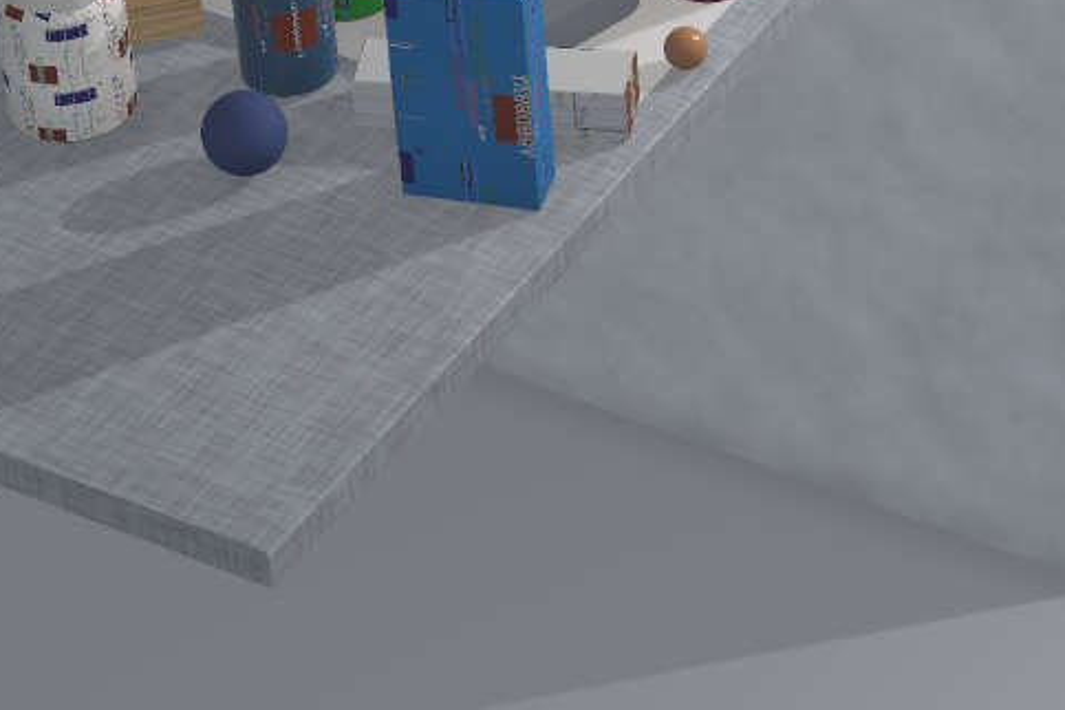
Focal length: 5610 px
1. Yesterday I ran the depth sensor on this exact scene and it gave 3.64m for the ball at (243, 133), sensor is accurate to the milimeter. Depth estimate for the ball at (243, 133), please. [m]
3.64m.
